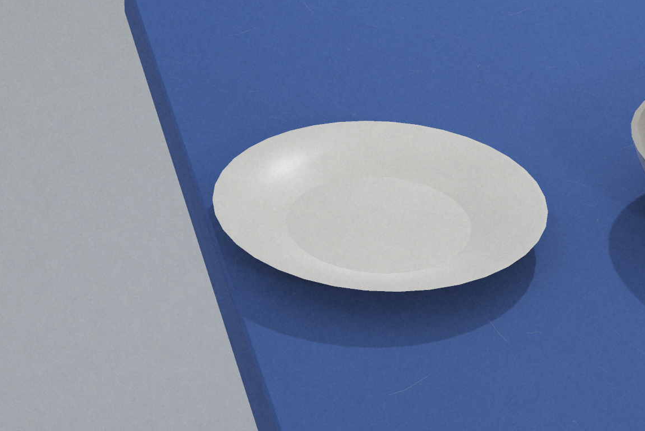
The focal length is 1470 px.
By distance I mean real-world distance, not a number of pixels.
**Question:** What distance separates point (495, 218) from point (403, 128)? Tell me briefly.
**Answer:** About 84 mm, straight-line.

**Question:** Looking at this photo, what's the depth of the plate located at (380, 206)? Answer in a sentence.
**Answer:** It's 699 mm away.

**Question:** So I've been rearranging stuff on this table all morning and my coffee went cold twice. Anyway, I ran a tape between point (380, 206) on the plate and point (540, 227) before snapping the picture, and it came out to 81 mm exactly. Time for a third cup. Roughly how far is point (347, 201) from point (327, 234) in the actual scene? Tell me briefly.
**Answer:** 32 mm

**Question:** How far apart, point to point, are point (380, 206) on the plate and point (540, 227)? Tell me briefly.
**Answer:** From what you told me, 81 mm.

